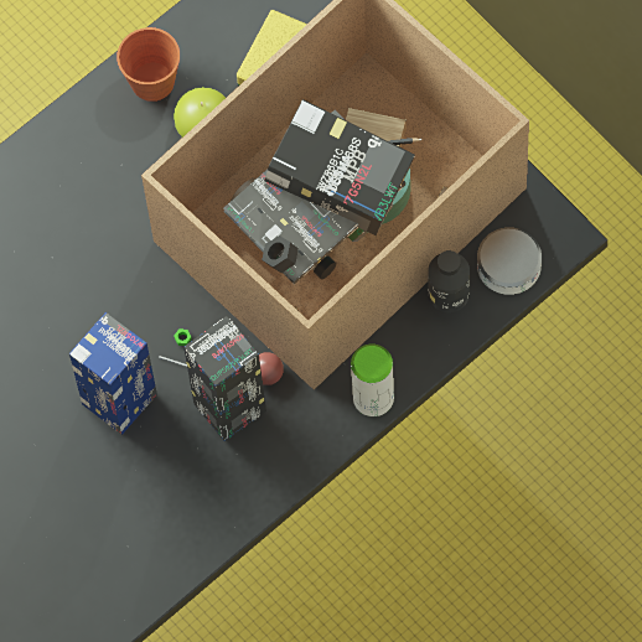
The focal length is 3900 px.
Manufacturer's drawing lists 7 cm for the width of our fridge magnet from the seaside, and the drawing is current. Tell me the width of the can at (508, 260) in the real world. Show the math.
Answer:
Distance ≈ 512.4 cm
Endpoints: (477, 260), (540, 260)
Size in pixels = 540 − 477 = 63 px
Actual size = distance × size in pixels ÷ focal length = 512.4 × 63 ÷ 3900 = 8.3 cm
